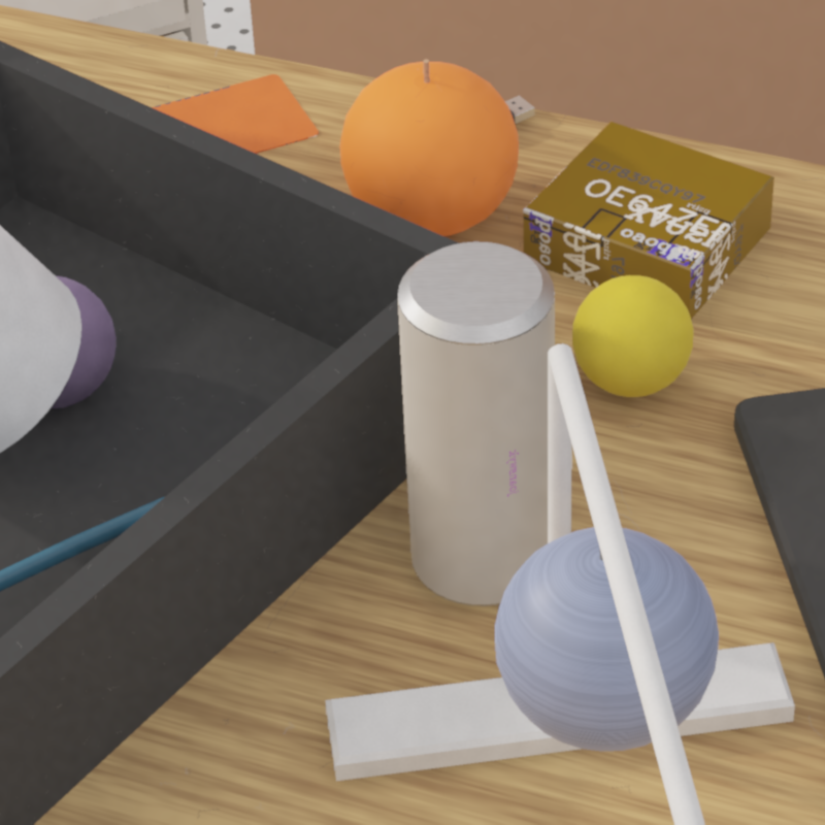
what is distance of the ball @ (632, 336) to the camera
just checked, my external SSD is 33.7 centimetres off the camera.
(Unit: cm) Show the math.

Real size ≈ 4.7 cm
Opposite edges: (572, 336), (692, 336)
Size in the image = 692 - 572 = 120 px
Focal length ≈ 2550 px
Distance from the camera = focal length · real size / size in the image = 2550 · 4.7 / 120 = 99.9 cm
